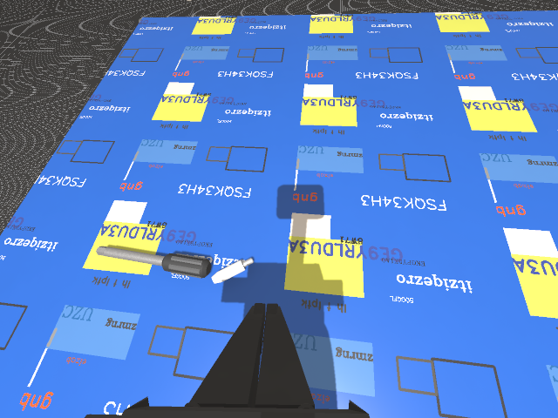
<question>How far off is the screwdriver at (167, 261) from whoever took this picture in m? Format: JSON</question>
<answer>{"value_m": 0.24}</answer>
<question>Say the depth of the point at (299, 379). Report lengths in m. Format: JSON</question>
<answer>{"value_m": 0.09}</answer>
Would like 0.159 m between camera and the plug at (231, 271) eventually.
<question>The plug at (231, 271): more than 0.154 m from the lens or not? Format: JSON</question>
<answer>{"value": true}</answer>
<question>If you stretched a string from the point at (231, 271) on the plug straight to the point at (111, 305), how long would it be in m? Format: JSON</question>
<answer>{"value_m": 0.126}</answer>
